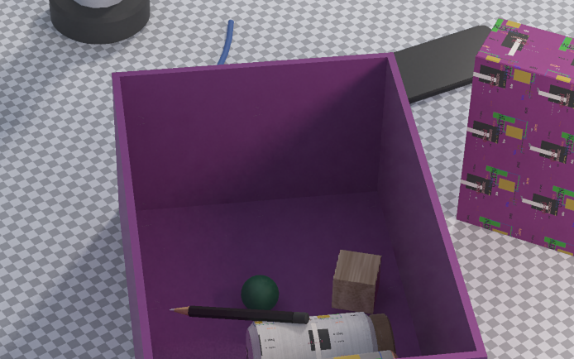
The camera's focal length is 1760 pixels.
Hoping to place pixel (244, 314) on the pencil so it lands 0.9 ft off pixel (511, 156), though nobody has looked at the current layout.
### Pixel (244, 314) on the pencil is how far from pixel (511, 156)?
about 1 ft

